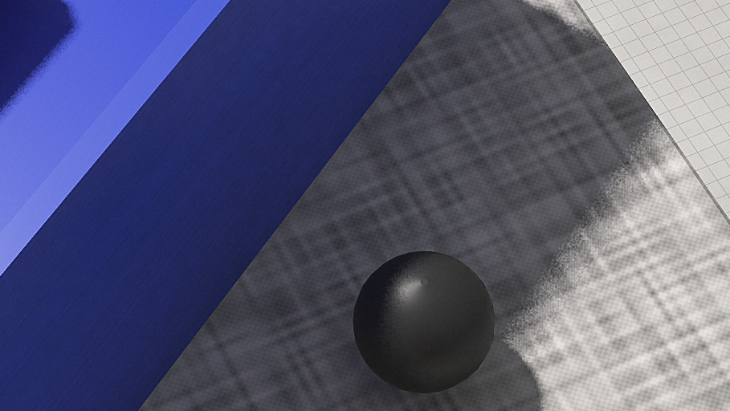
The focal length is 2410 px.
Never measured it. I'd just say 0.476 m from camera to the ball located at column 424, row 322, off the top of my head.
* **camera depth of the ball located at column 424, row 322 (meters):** 0.678
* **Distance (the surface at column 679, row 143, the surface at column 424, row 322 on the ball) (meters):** 0.875
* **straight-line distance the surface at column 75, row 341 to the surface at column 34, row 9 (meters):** 0.182
